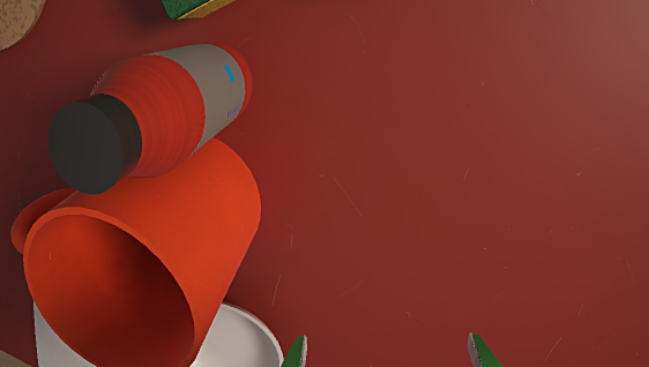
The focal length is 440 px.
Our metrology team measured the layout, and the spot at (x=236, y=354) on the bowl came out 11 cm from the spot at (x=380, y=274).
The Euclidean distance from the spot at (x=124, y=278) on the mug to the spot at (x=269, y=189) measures 8.7 cm.
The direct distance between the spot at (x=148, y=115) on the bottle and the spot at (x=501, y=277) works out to 19.7 cm.
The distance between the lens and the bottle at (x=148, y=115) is 11.8 cm.
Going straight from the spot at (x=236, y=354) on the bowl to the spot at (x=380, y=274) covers 11 cm.
